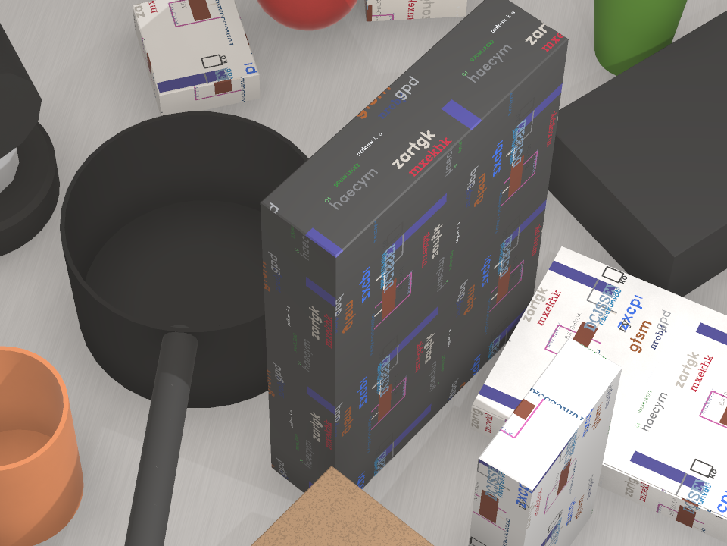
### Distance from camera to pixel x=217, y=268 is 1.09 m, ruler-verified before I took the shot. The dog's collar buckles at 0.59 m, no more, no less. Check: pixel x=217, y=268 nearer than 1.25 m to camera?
Yes.

